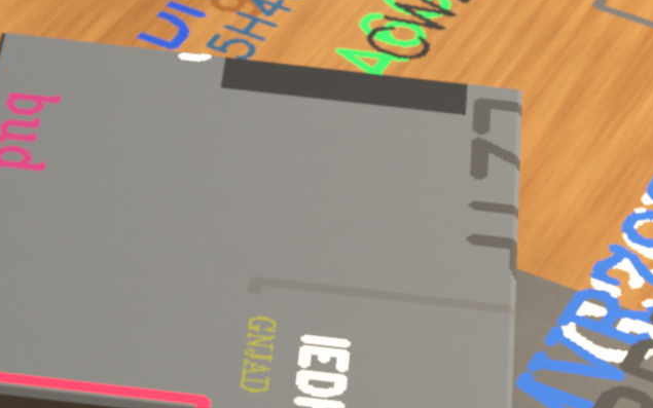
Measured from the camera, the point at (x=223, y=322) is 43.8 cm away.
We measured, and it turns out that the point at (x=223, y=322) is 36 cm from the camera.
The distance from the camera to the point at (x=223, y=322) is 36 cm.
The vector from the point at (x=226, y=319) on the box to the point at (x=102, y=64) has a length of 4.9 cm.
